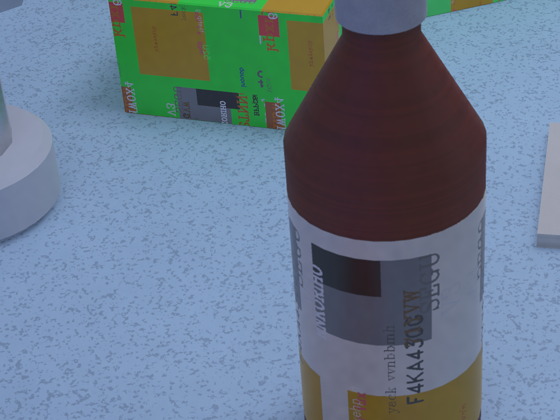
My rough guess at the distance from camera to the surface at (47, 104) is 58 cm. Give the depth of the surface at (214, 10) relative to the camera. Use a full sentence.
The z-distance from the camera to the surface at (214, 10) is 71.9 cm.

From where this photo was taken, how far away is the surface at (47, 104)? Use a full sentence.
The surface at (47, 104) has a depth from the camera of 78.9 cm.

